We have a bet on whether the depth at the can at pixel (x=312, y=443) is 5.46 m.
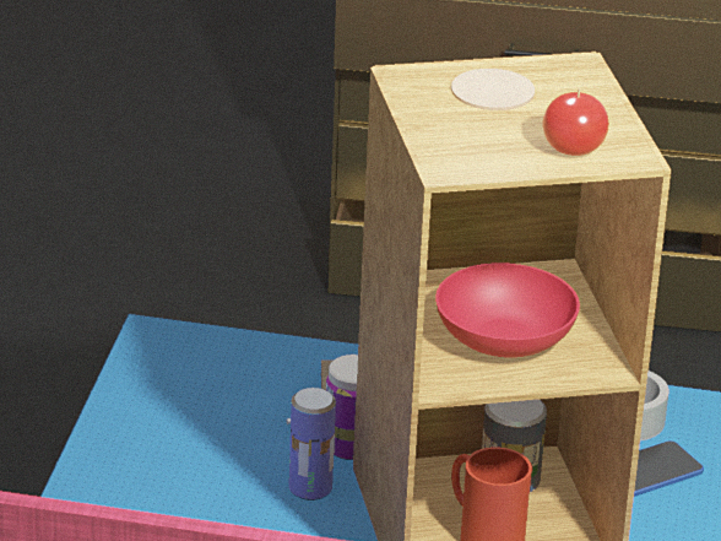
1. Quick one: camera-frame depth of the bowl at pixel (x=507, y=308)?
about 3.13 m
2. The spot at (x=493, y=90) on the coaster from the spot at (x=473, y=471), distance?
about 0.47 m
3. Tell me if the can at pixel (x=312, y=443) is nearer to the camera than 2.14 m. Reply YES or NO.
NO
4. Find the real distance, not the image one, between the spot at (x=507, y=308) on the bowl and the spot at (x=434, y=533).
about 0.3 m
